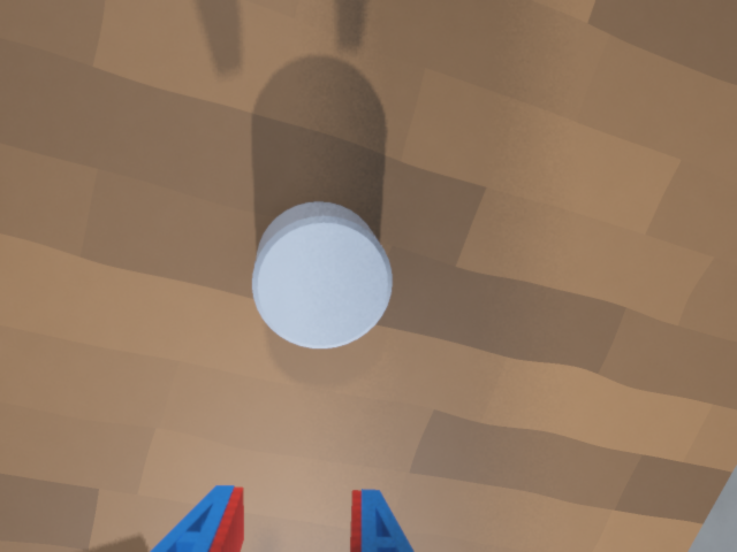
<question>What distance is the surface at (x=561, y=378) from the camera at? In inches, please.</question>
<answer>6.7 inches</answer>
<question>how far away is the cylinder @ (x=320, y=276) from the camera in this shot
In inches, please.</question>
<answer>4.9 inches</answer>
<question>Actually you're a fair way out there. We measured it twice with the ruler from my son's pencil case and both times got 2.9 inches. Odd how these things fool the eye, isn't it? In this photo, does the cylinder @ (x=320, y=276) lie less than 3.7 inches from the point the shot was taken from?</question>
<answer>yes</answer>
